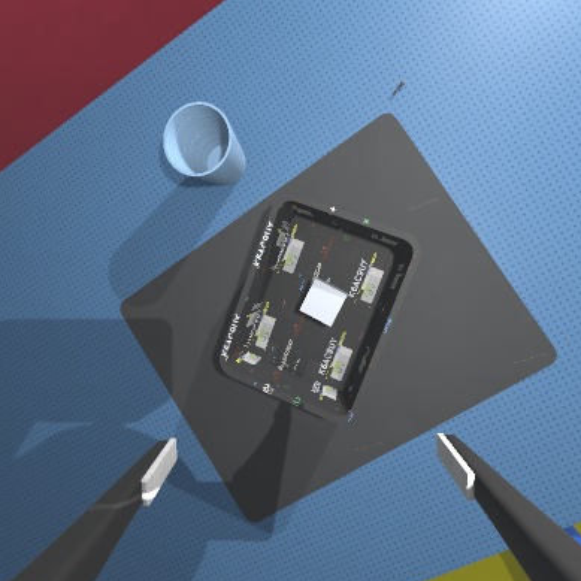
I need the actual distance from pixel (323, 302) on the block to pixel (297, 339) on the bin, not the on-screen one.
~8cm

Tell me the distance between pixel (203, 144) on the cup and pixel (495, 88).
~37.1cm

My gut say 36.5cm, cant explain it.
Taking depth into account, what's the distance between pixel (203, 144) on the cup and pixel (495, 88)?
~37.1cm

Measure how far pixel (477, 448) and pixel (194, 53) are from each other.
~65.3cm

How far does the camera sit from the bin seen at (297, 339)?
~45.8cm

